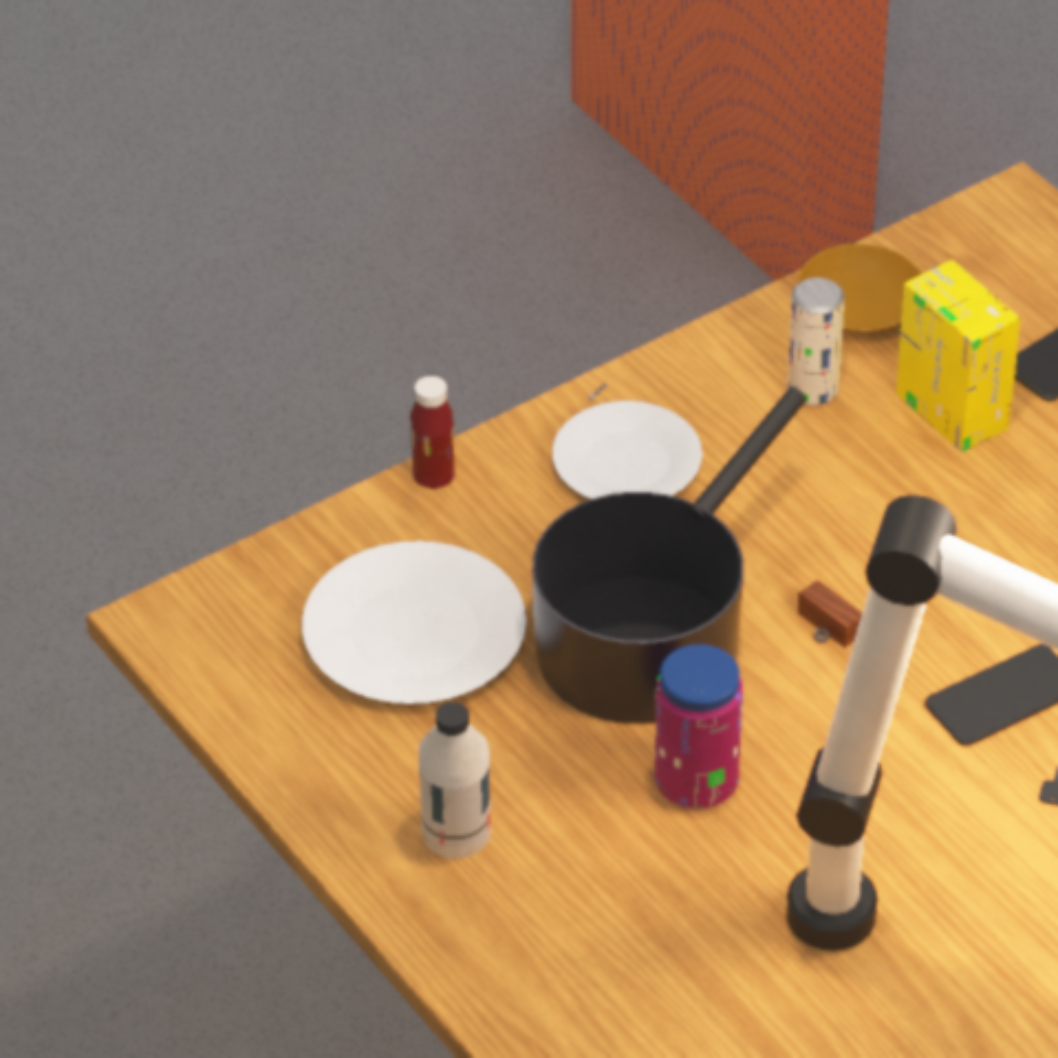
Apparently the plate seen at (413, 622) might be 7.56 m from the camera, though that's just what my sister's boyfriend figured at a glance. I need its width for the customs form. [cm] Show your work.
Distance from the camera ≈ 384.7 cm
Edges: (303, 622), (523, 622)
Size in the image = 523 - 303 = 220 px
Focal length ≈ 4020 px
True size = distance from the camera · size in the image / focal length = 384.7 · 220 / 4020 = 21.1 cm
